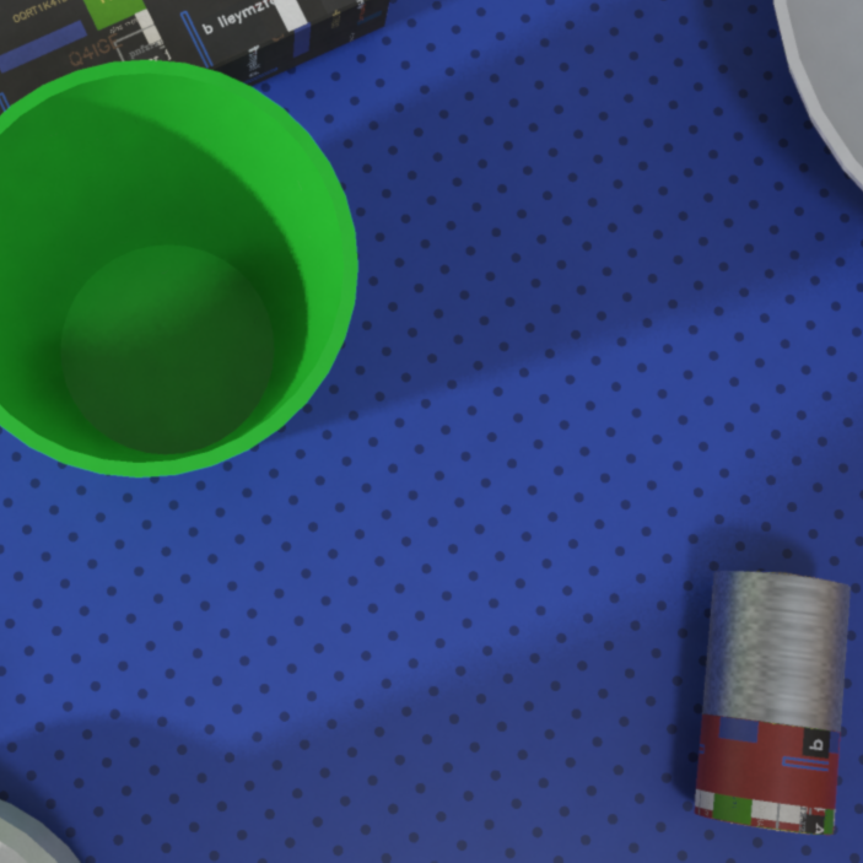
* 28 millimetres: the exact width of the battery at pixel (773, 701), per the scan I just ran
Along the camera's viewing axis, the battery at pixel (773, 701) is 335 millimetres out.
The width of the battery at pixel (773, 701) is 28 millimetres.
